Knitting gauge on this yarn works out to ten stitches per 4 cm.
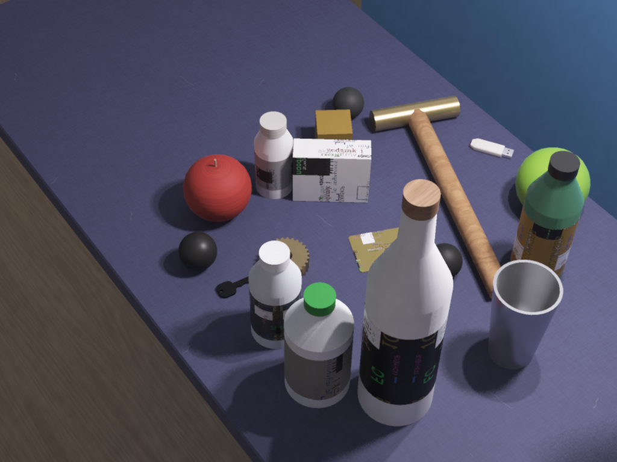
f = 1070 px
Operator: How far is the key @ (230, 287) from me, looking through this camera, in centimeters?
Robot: 116.6
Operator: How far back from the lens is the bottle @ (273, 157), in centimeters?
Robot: 120.2
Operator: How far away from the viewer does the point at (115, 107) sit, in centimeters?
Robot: 135.4
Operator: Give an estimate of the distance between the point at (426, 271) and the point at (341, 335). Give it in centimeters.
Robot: 13.7
